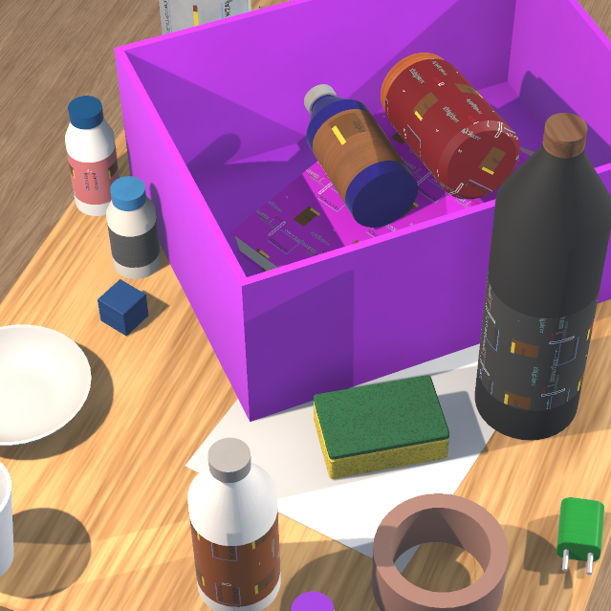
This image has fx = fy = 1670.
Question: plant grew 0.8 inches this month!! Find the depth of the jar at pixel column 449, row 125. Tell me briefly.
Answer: The jar at pixel column 449, row 125 sits about 55.4 inches away.

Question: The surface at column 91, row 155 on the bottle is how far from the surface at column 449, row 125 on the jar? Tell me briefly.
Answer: roughly 12.8 inches

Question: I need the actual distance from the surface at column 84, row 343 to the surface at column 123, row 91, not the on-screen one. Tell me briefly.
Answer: That's roughly 8.8 inches.

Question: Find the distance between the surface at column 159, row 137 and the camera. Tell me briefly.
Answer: Roughly 54.7 inches.

